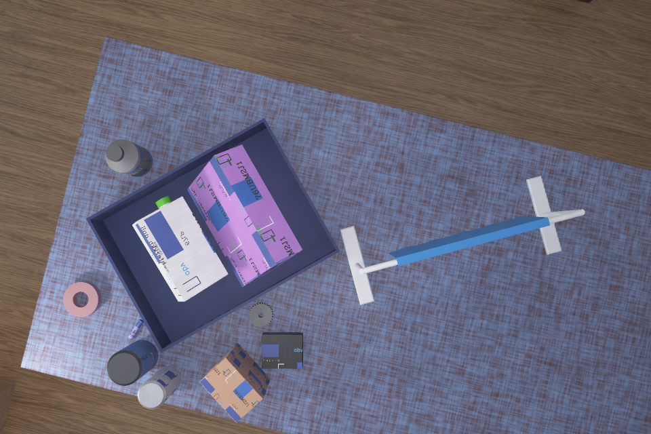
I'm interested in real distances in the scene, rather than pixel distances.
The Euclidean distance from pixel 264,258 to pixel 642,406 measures 83.9 centimetres.
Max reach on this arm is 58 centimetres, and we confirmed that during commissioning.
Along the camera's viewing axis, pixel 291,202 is 130.6 centimetres out.
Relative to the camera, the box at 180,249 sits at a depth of 117.3 centimetres.
